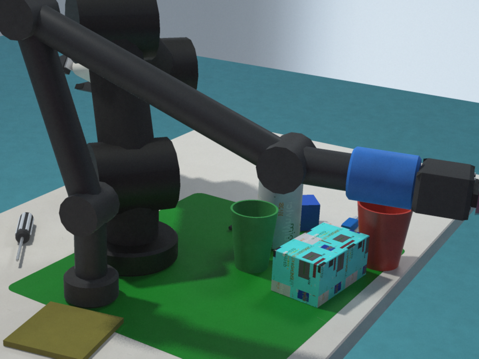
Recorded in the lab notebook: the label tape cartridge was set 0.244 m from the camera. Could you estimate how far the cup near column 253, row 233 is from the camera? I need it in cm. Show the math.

True size ≈ 5.6 cm
Edges: (232, 236), (273, 236)
Size in pixels = 273 - 232 = 41 px
Focal length ≈ 850 px
Distance from the camera = focal length * true size / size in pixels = 850 * 5.6 / 41 = 116.1 cm
